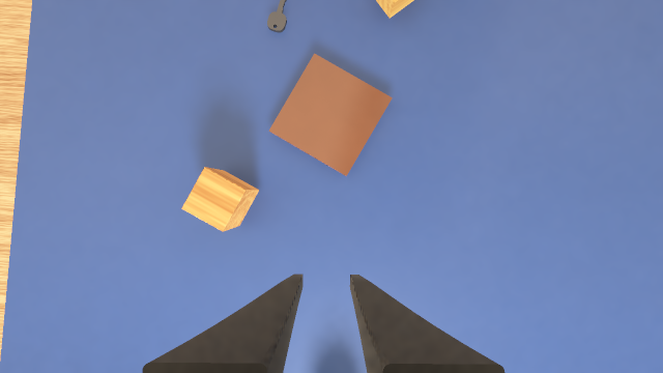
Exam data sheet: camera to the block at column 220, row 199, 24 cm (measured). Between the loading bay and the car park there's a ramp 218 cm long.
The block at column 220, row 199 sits 24 cm from the camera.
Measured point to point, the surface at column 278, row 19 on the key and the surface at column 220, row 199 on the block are 20 cm apart.
